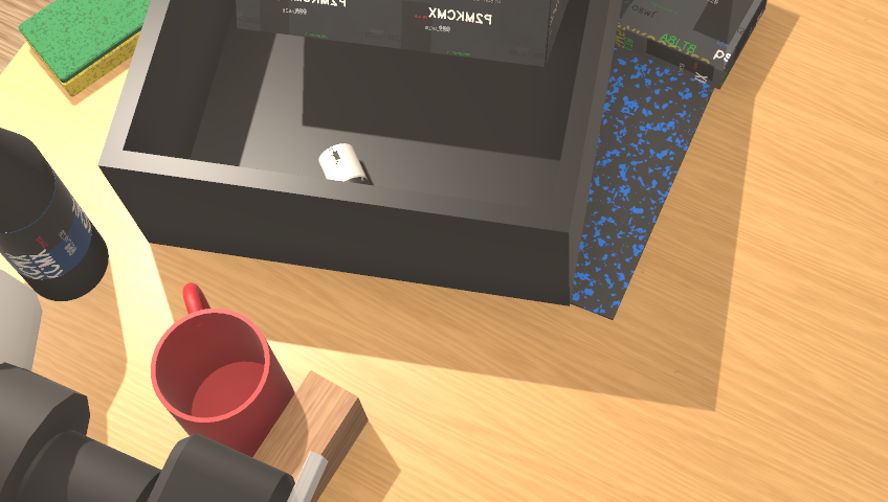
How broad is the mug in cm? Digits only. 8.9
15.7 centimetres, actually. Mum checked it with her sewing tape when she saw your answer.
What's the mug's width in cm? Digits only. 15.7
